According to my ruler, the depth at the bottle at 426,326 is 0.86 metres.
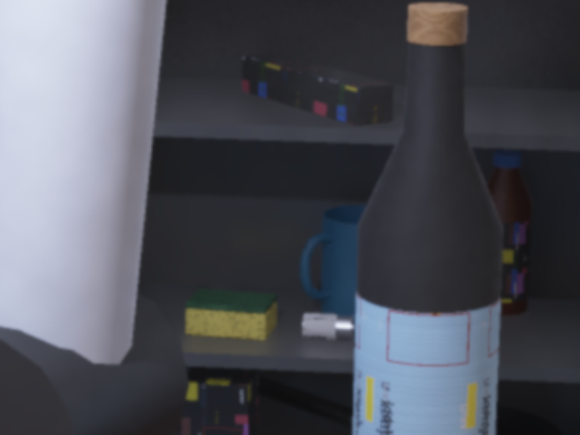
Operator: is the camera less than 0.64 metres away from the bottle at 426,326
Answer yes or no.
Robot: No.
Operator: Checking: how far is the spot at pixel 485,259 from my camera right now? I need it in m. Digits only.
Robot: 0.86
